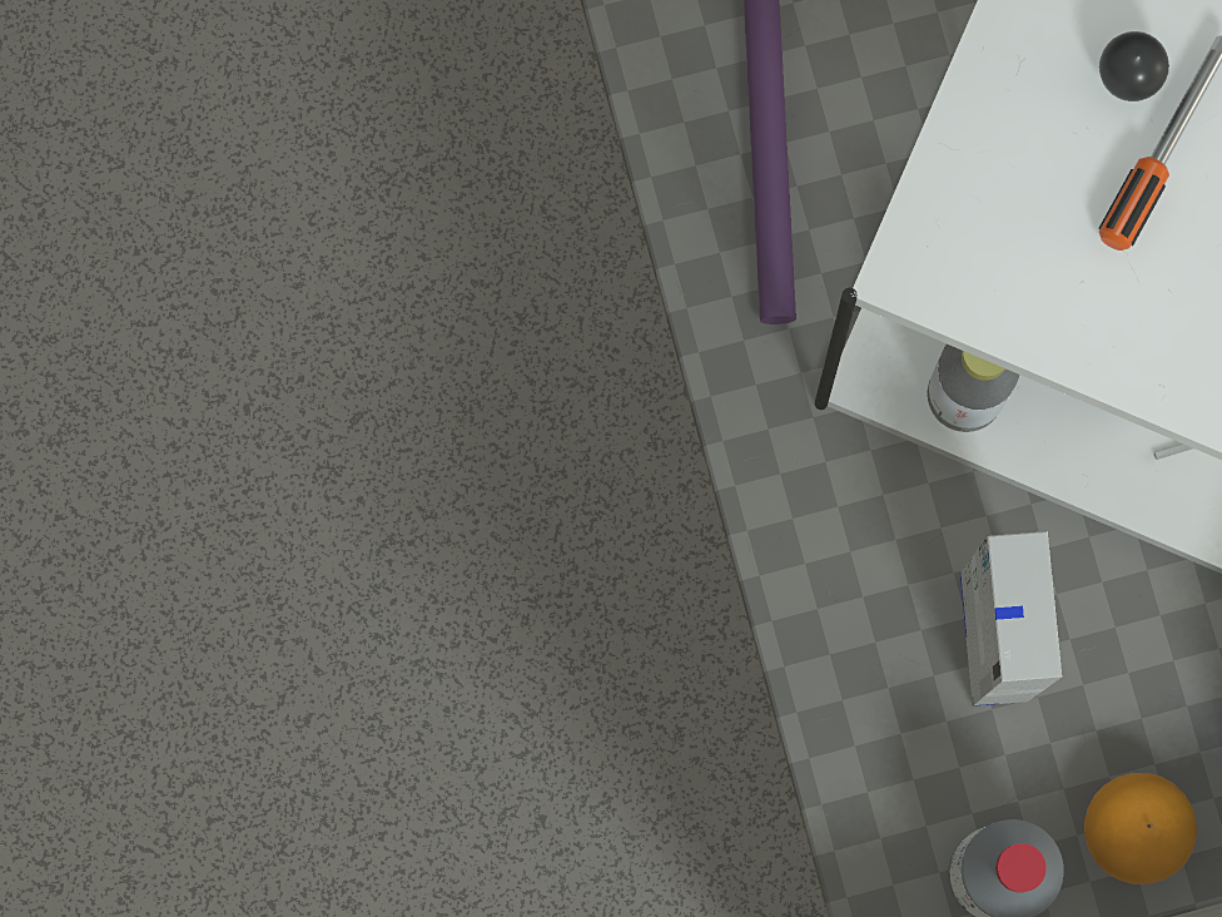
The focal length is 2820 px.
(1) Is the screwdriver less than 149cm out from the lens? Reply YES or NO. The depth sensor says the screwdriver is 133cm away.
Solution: YES.
